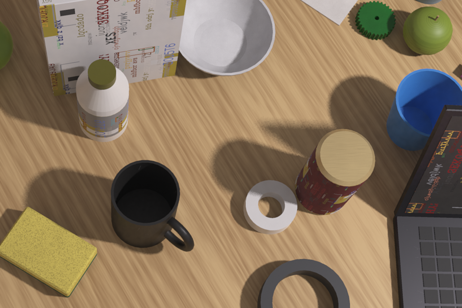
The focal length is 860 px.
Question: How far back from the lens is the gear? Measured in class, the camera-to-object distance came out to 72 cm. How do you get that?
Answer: Distance from the camera = 72.0 cm (given)
So the depth is 72.0 cm.
